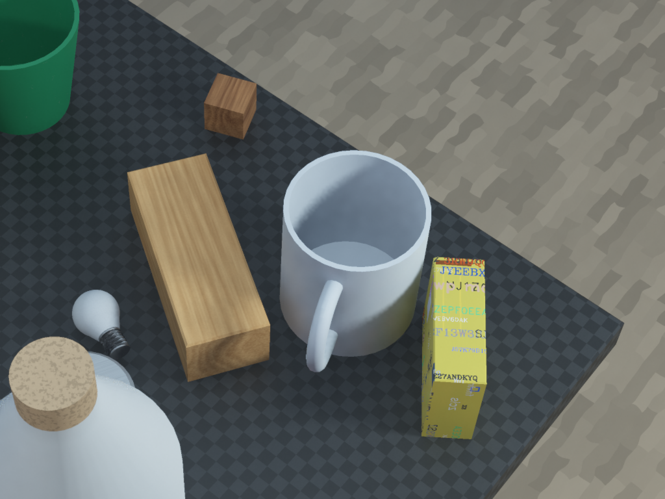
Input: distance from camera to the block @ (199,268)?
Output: 0.896 meters
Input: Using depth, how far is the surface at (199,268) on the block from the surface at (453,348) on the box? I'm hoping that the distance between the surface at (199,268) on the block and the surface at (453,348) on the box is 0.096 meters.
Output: 0.159 meters
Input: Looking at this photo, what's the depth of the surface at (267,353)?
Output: 0.904 meters
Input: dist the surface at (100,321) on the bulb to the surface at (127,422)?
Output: 0.316 meters
